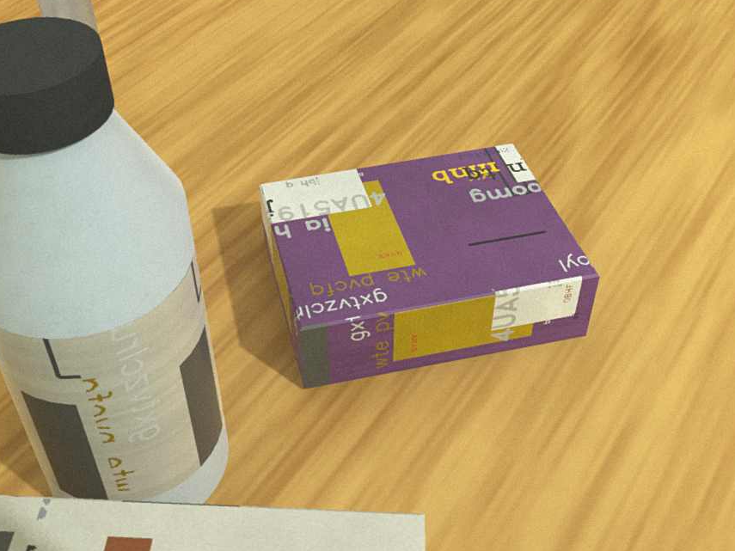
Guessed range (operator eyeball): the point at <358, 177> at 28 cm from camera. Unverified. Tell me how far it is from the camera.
It's about 31.3 cm away.
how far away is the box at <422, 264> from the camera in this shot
28 cm or so.
